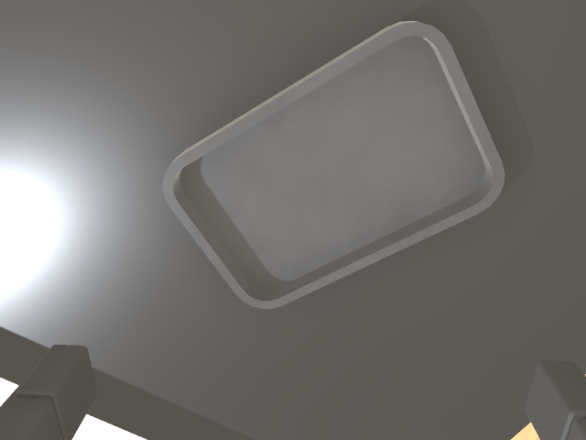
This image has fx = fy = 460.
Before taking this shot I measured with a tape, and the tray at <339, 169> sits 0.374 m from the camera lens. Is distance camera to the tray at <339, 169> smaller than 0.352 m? No
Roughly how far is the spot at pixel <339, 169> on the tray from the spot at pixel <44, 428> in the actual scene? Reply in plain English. The vector from the spot at pixel <339, 169> on the tray to the spot at pixel <44, 428> has a length of 0.3 m.
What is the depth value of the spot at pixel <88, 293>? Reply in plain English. The range from the camera to the spot at pixel <88, 293> is 0.443 m.
